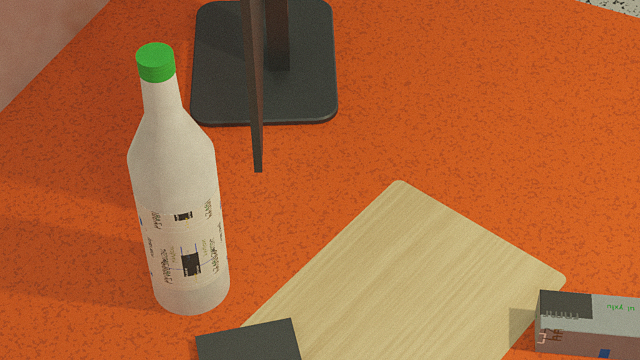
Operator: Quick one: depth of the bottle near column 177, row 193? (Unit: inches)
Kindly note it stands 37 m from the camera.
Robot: I think there's been a mix-up: it looks like 37.2 inches, not 37 m.
